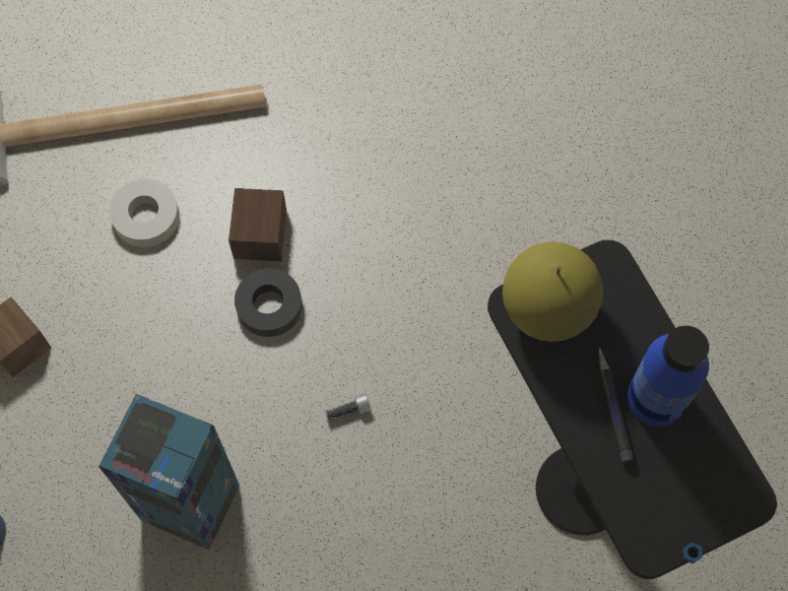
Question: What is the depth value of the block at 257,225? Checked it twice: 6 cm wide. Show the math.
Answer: Actual size ≈ 6.0 cm, as given
Endpoints: (230, 223), (283, 226)
Size in pixels = √((283 - 230)² + (226 - 223)²) = 53 px
Focal length ≈ 1320 px
Depth = focal length × actual size / size in pixels = 1320 × 6.0 / 53 = 149.4 cm
